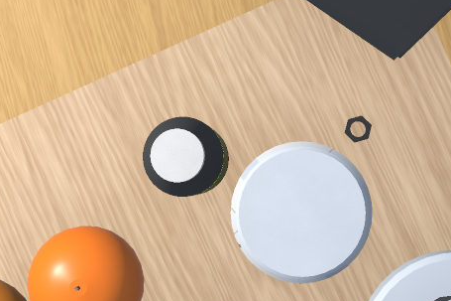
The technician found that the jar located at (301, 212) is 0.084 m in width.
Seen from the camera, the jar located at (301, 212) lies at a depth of 0.804 m.
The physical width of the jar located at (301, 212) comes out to 0.084 m.
